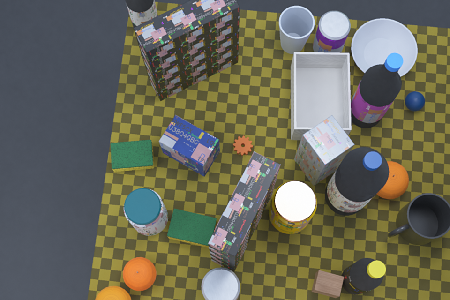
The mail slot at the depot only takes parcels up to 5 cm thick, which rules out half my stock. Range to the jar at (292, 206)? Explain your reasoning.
Actual size ~ 8.4 cm
Edge pixels: (272, 200), (313, 214)
Apparent size = sqrt((313 - 272)**2 + (214 - 200)**2) = 43 px
Focal length ~ 740 px
Distance = focal length * actual size / apparent size = 740 * 8.4 / 43 = 144.6 cm
